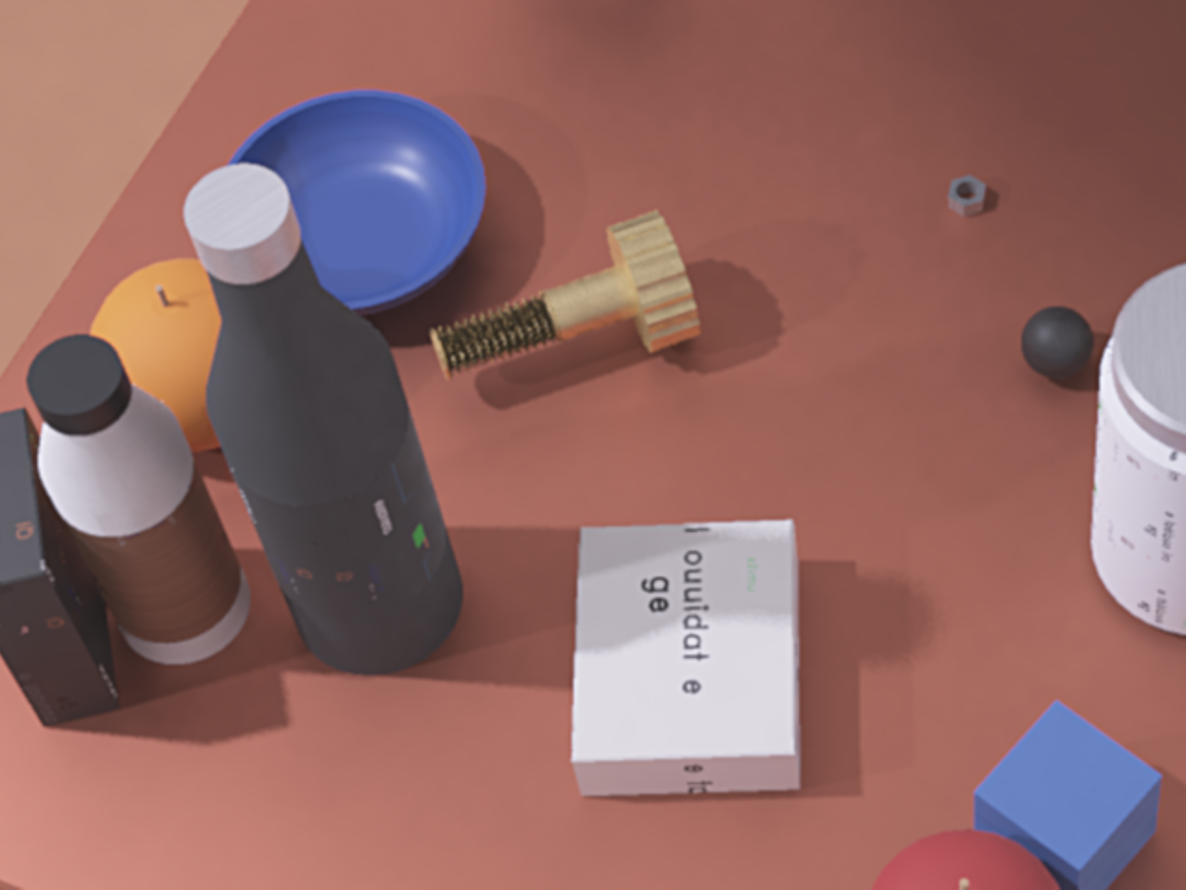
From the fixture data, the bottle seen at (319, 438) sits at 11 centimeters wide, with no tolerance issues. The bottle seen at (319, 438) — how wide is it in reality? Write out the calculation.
Real size = 11.0 cm (your figure)
Answer: 11.0 cm
